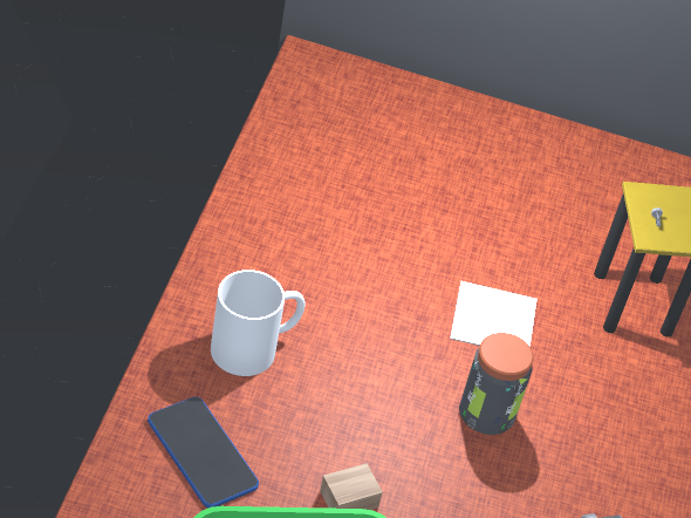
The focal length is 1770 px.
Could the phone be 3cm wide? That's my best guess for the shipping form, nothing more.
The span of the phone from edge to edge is 7cm.
